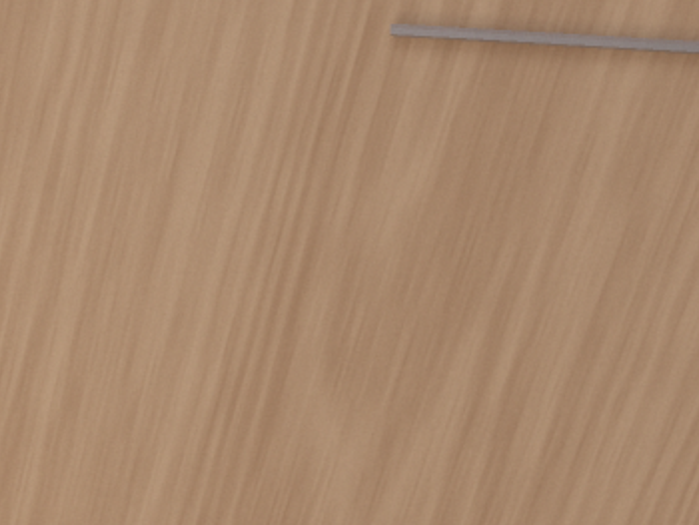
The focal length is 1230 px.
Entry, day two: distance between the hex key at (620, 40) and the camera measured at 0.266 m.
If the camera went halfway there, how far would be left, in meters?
0.133 m.
